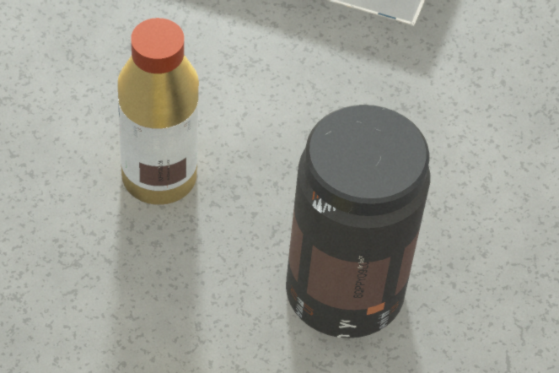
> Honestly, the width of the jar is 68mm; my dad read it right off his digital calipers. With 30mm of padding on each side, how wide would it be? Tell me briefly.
That would be 128mm.
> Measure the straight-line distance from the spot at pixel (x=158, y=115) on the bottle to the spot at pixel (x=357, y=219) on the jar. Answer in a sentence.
In the real scene, the spot at pixel (x=158, y=115) on the bottle and the spot at pixel (x=357, y=219) on the jar are separated by 146mm, point to point.
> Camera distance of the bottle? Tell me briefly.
The bottle has a depth from the camera of 951mm.
